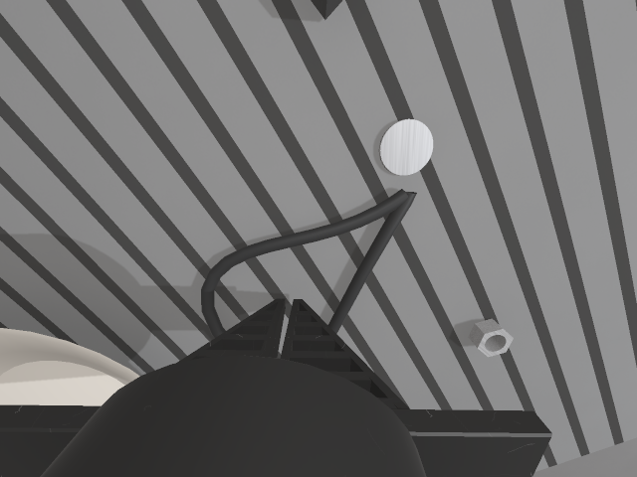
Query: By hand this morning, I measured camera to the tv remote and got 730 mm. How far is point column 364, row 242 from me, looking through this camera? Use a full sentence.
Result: Along the camera's viewing axis, point column 364, row 242 is 117 mm out.
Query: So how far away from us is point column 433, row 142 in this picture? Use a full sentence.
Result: Relative to the camera, point column 433, row 142 sits at a depth of 101 mm.
